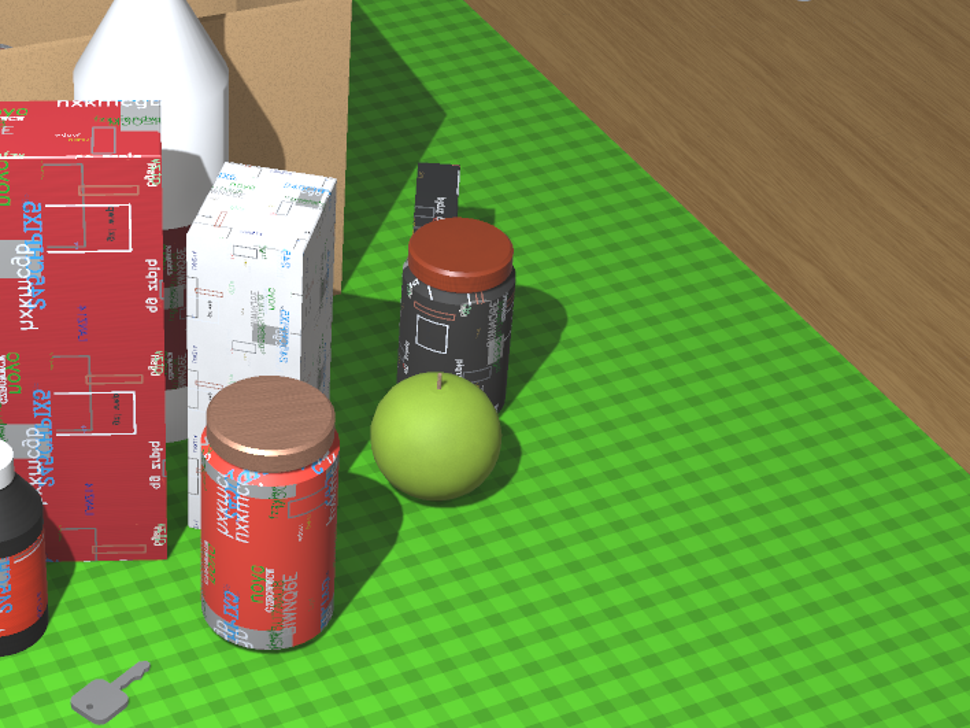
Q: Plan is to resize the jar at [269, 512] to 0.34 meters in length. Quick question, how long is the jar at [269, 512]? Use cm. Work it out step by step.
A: Distance from the camera ≈ 132.3 cm
Endpoints: (269, 376), (269, 649)
Size in pixels = 649 − 376 = 273 px
Focal length ≈ 2460 px
Actual size = distance from the camera × size in pixels / focal length = 132.3 × 273 / 2460 = 14.7 cm
